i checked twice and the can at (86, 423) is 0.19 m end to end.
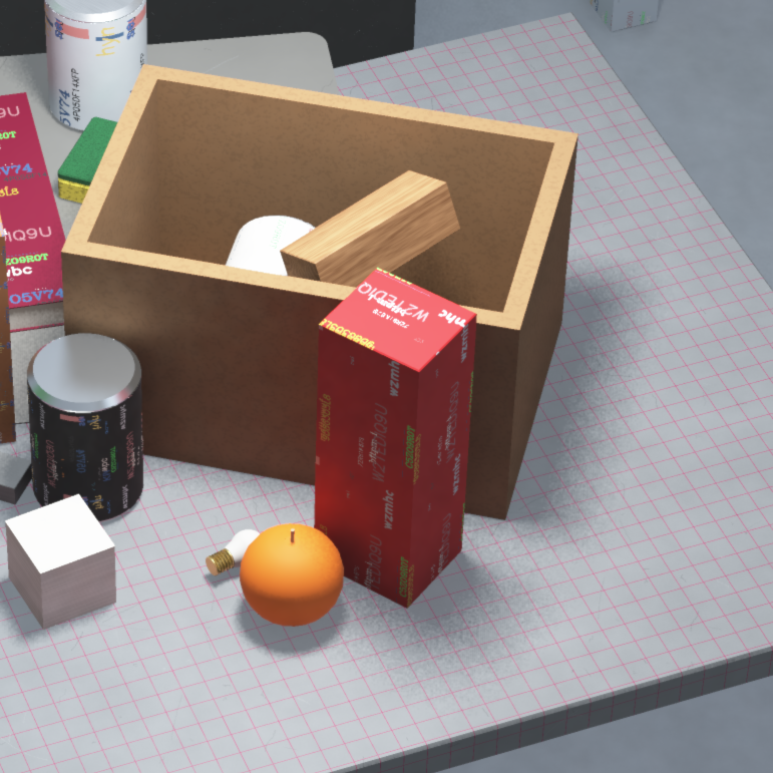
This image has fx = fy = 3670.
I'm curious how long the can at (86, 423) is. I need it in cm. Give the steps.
Physical size = 19.0 cm (your figure)
So the length is 19.0 cm.
